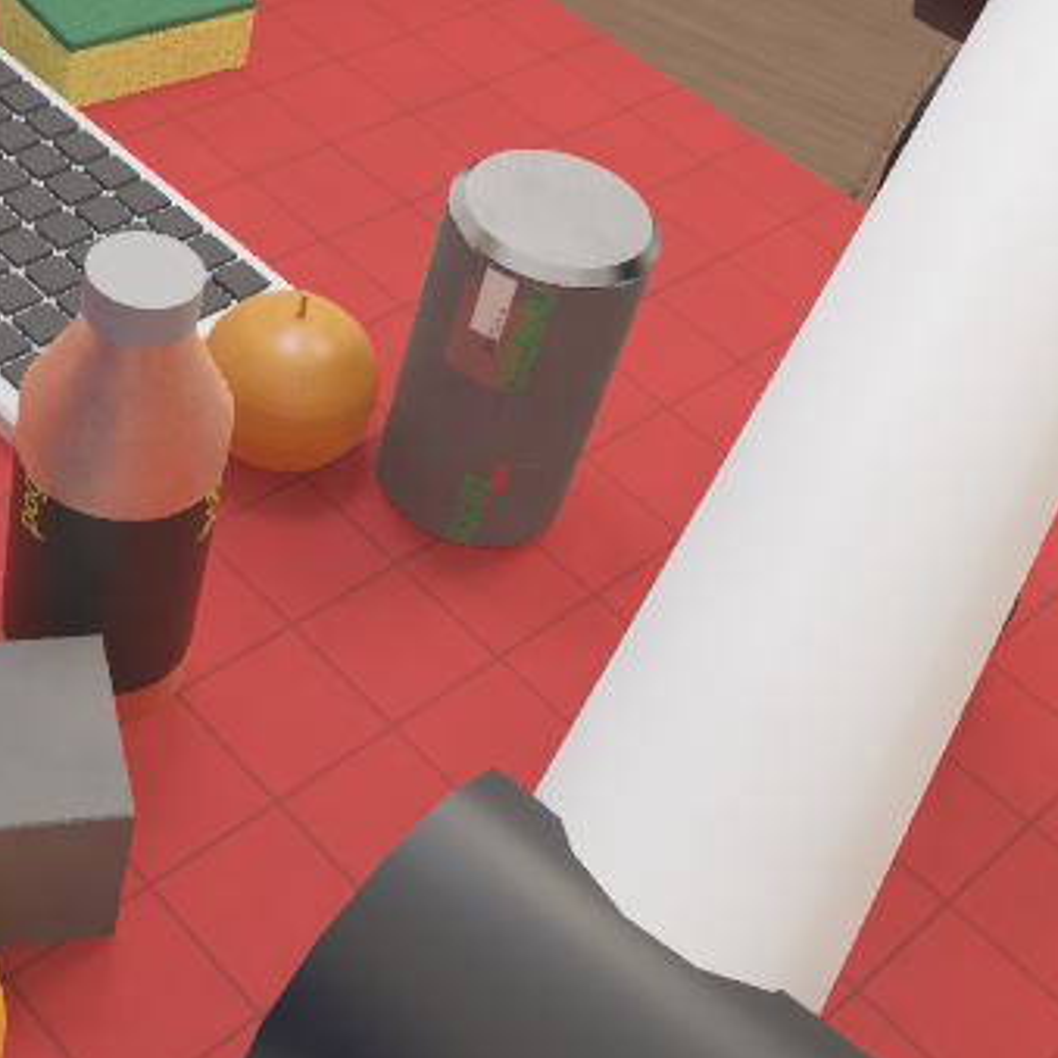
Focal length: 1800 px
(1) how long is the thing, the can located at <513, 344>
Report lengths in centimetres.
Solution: About 13.1 centimeters.
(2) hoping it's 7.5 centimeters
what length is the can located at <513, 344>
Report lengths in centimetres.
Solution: About 13.1 centimeters.
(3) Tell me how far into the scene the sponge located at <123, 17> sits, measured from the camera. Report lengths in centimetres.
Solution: About 74.6 centimeters.
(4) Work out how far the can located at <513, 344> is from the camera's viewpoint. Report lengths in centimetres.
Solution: About 54.1 centimeters.
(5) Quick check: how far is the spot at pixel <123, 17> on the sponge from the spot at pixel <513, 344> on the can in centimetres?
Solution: About 28.4 centimeters.
